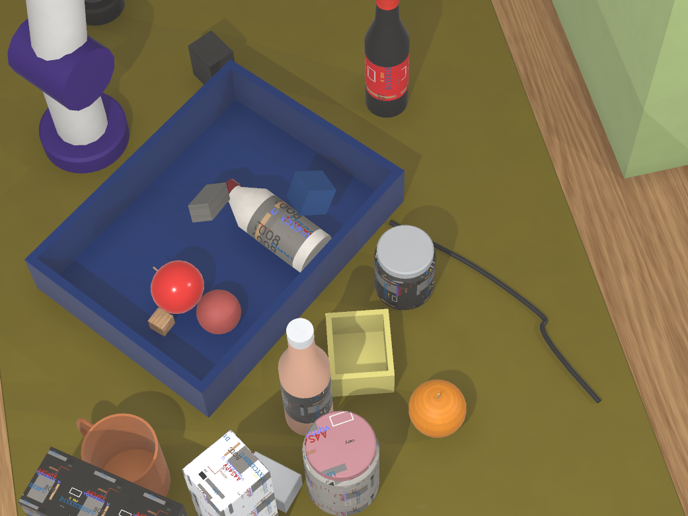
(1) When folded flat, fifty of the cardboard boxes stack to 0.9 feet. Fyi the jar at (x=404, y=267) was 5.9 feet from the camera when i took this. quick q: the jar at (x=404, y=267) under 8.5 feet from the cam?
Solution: Yes
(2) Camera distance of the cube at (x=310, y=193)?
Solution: About 6.1 feet
